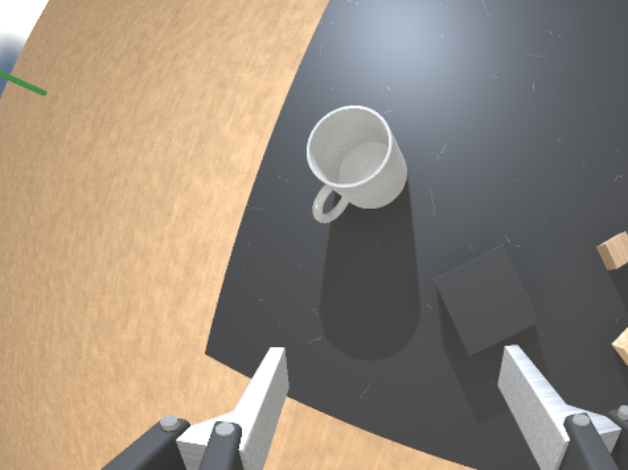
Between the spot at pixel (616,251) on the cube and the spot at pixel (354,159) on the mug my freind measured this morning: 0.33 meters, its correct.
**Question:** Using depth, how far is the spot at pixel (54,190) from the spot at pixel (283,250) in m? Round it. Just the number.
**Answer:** 2.23

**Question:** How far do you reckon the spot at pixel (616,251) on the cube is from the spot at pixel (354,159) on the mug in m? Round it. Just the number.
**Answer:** 0.33

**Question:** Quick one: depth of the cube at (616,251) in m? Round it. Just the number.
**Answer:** 0.31

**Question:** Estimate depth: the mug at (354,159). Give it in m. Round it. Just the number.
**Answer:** 0.46

